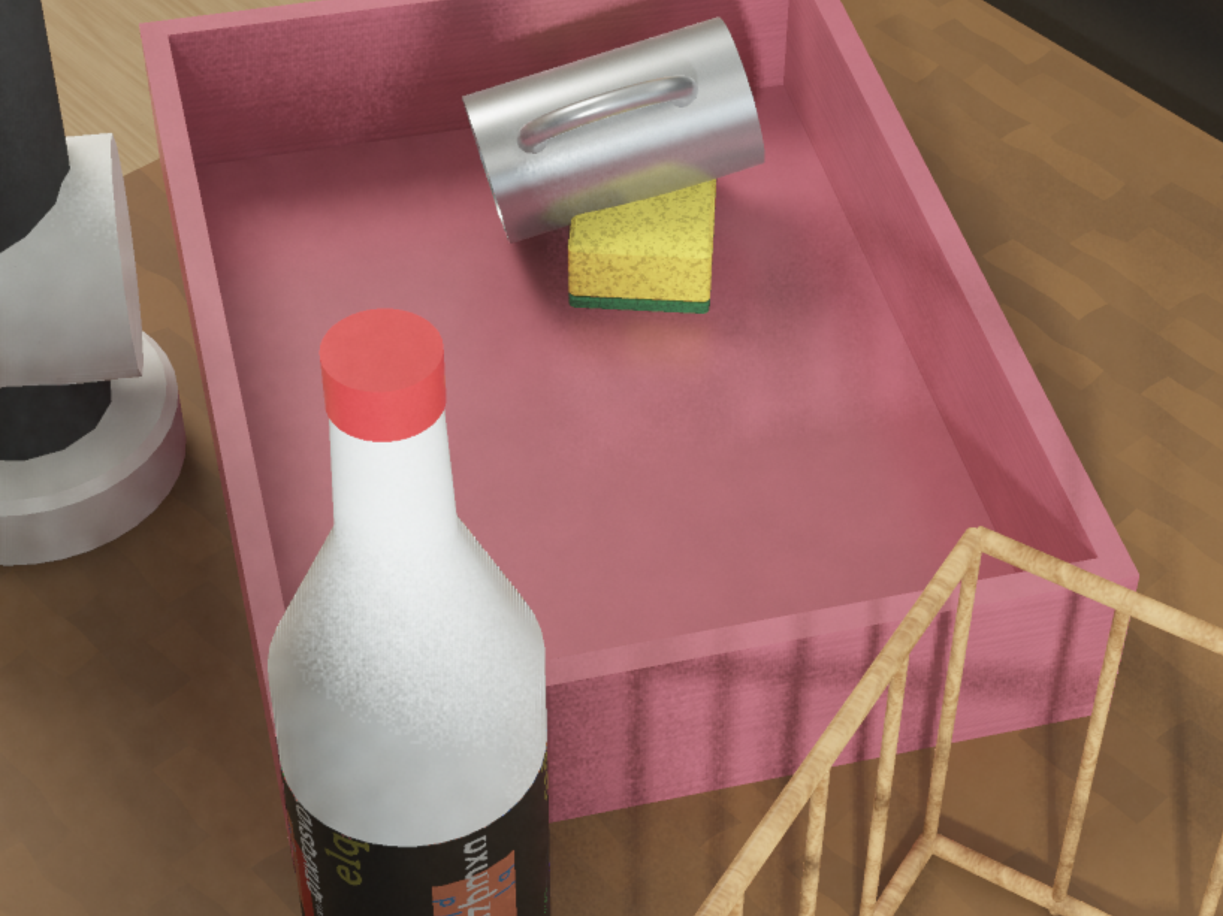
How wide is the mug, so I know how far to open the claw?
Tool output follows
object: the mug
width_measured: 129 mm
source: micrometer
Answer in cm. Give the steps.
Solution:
True size ≈ 12.9 cm (from the question)
Answer: 12.9 cm
